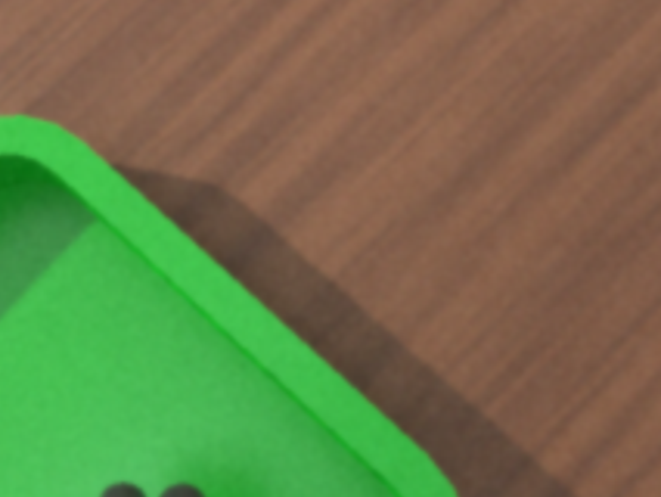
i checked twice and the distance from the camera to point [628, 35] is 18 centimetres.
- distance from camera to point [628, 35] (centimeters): 18
